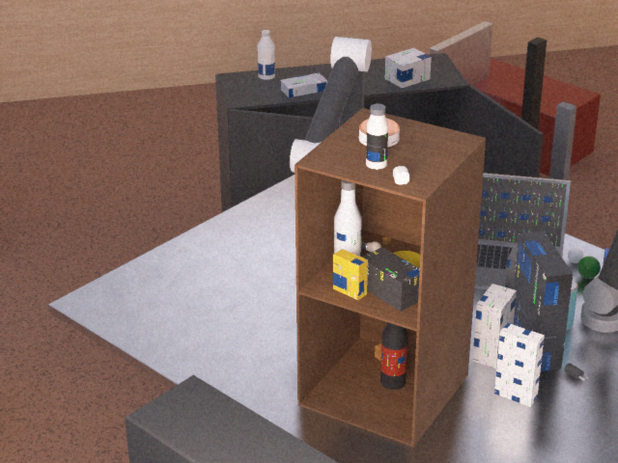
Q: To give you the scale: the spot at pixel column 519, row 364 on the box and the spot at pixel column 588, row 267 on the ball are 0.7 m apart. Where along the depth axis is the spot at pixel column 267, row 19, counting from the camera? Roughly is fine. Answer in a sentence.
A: It's 8.1 m away.
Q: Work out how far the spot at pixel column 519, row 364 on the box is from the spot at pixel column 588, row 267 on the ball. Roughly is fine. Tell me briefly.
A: 0.7 m
